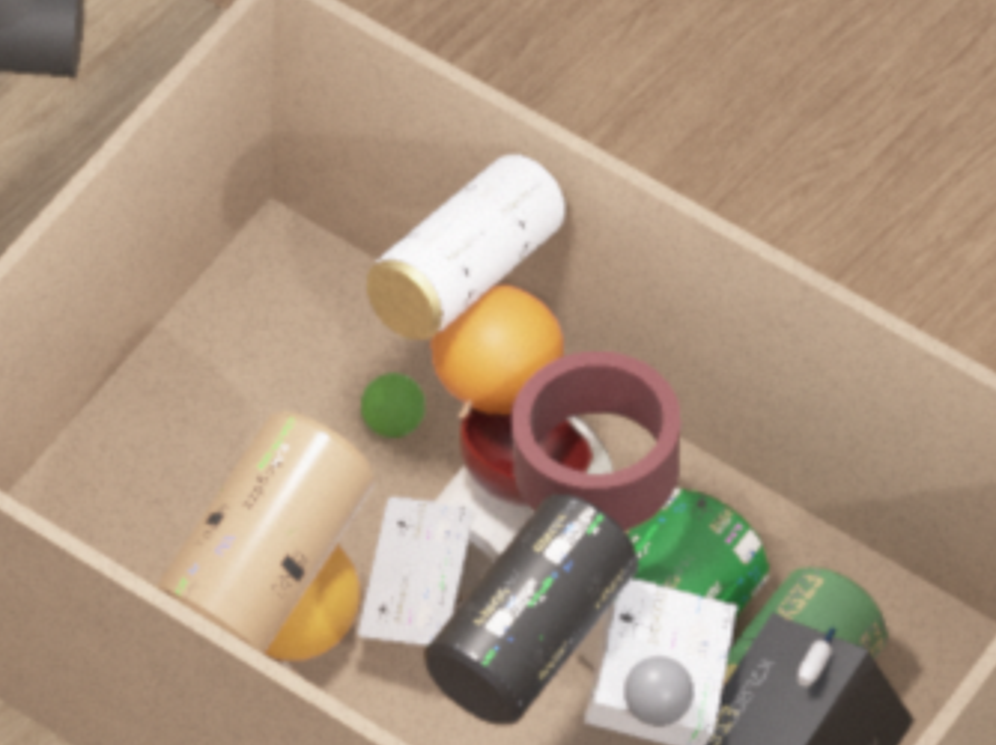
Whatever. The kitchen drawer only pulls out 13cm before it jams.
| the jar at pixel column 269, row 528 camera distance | 271cm |
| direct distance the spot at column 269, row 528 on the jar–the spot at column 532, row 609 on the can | 18cm |
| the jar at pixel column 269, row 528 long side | 13cm |
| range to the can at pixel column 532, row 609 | 261cm |
